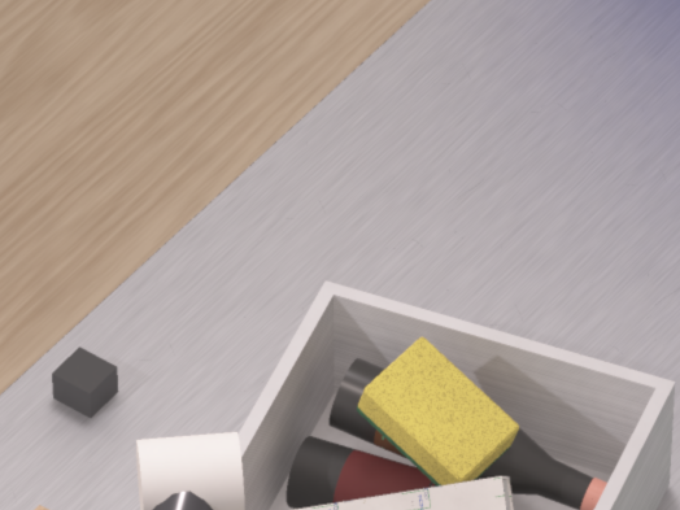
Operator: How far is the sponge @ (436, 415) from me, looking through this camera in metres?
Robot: 4.82 meters or so.
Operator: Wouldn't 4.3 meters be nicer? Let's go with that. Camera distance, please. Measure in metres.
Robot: It's about 4.82 meters away.
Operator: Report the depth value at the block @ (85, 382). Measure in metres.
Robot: 4.99 meters.
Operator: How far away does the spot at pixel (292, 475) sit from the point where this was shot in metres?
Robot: Somewhere near 4.88 meters.
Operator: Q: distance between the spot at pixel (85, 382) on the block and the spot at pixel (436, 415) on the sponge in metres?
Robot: Around 0.33 meters.
